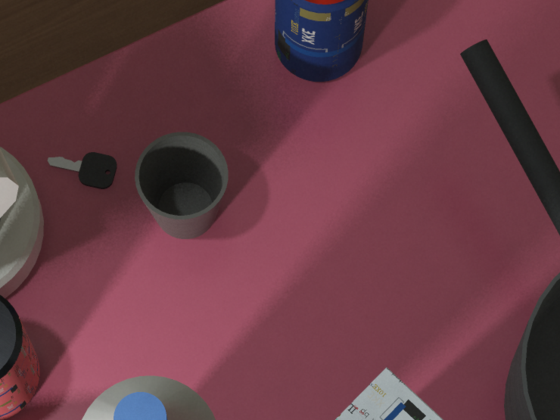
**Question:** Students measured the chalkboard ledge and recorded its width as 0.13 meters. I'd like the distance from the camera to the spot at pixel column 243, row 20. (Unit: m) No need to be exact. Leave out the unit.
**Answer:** 1.4

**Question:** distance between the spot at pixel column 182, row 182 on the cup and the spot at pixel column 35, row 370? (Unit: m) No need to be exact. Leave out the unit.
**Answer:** 0.2

